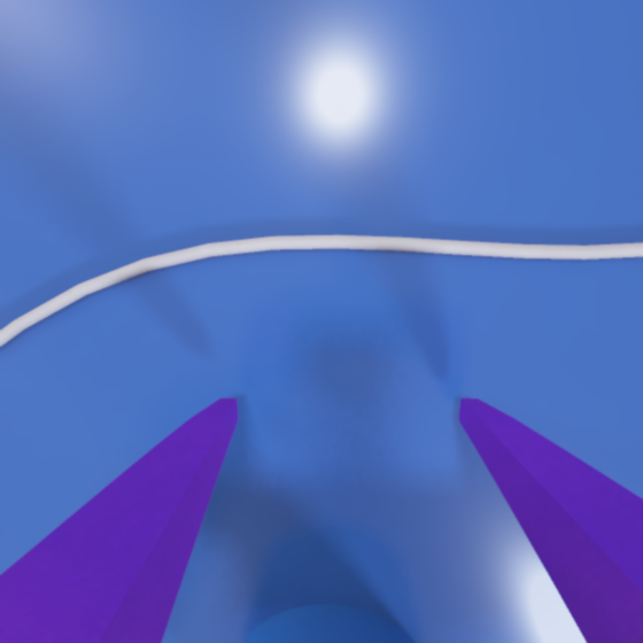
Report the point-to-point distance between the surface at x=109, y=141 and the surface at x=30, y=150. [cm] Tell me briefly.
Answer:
Roughly 2.8 centimeters in a straight line.
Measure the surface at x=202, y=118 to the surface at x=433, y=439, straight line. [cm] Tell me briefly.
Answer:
13.9 centimeters or so.
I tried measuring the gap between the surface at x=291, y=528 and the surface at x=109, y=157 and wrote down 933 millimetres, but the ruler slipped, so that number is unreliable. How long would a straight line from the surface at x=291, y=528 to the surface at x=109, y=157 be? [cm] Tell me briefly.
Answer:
That's roughly 15.6 centimeters.
